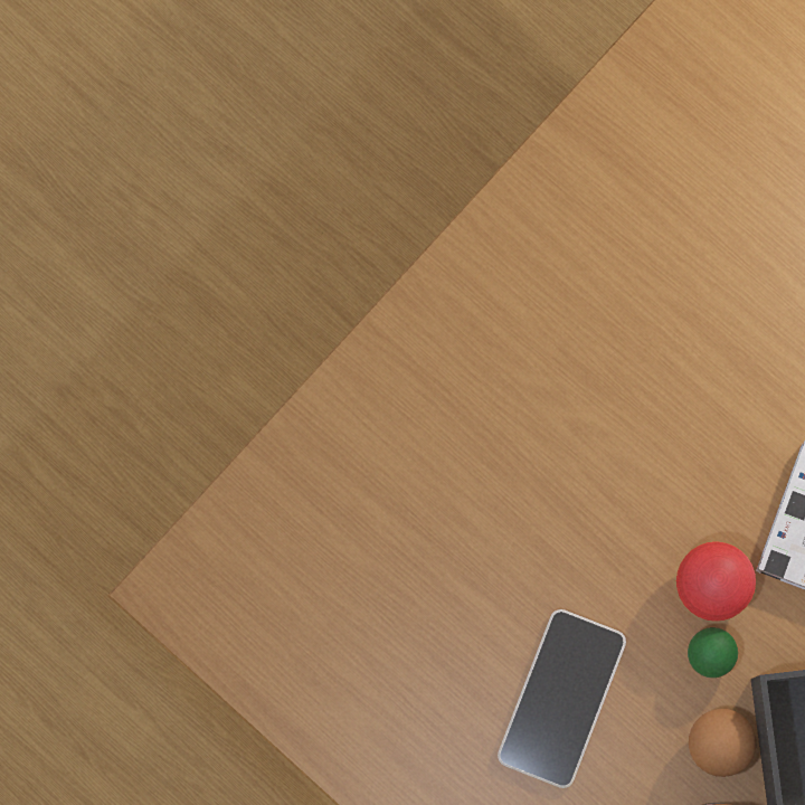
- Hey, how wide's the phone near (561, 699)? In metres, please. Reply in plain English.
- Roughly 0.07 m.
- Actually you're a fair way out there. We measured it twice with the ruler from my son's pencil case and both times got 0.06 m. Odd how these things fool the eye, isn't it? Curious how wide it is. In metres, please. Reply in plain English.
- 0.06 m wide.
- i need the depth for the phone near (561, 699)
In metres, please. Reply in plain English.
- It's 1.79 m away.
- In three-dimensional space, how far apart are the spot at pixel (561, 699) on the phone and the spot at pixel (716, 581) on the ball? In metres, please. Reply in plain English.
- 0.15 m
